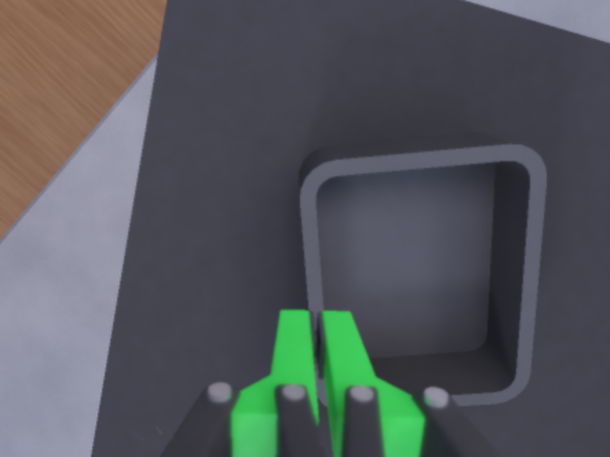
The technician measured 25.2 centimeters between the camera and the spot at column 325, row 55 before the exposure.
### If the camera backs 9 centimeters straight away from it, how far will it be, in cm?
34.2 centimeters

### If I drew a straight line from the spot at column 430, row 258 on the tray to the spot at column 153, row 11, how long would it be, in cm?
around 71.6 centimeters

